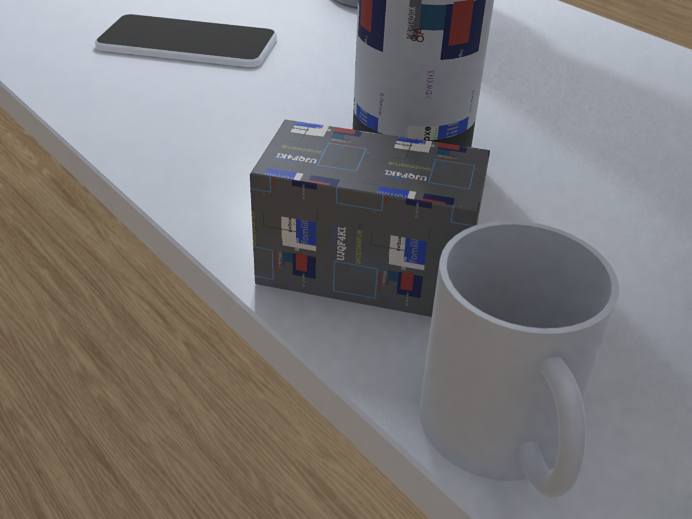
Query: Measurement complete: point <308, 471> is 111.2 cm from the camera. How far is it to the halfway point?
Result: 55.6 cm
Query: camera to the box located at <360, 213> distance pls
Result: 38.8 cm
